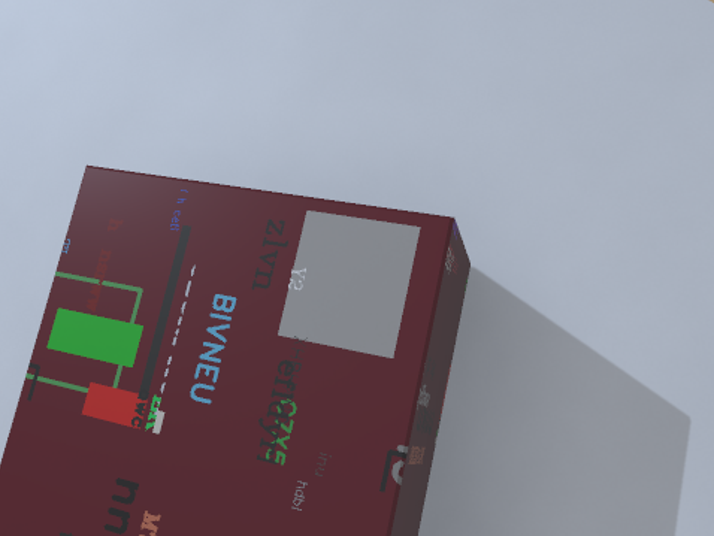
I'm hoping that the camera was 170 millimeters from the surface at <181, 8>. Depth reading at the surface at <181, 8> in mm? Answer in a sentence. The surface at <181, 8> sits 257 millimeters from the camera.
